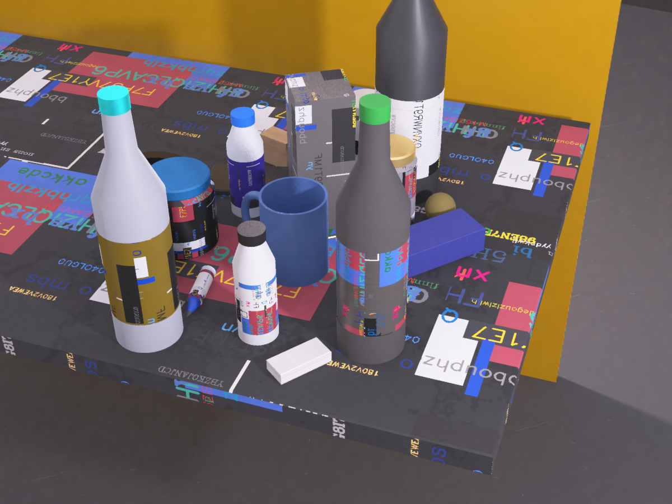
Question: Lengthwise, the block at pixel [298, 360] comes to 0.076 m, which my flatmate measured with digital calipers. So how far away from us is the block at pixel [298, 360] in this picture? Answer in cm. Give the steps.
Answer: Physical span = 7.6 cm (from the question)
Edge pixels: (271, 373), (326, 347)
Apparent span = √((326 − 271)² + (373 − 347)²) = 61 px
Focal length ≈ 1010 px
Depth = focal length × physical span ÷ apparent span = 1010 × 7.6 ÷ 61 = 125.8 cm
